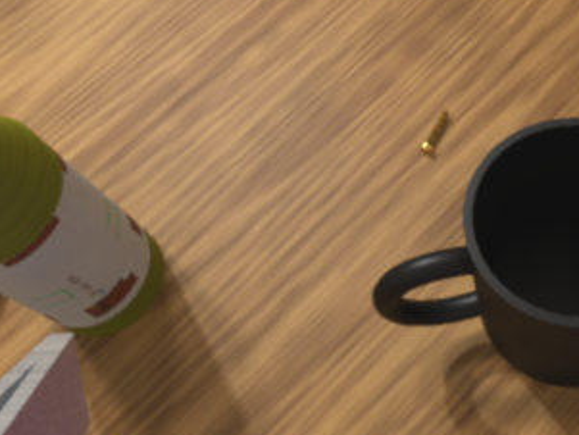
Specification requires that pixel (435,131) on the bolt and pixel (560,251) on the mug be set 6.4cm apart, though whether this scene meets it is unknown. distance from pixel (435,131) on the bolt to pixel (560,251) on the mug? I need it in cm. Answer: 8cm.
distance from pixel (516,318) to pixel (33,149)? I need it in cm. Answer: 17.1cm.
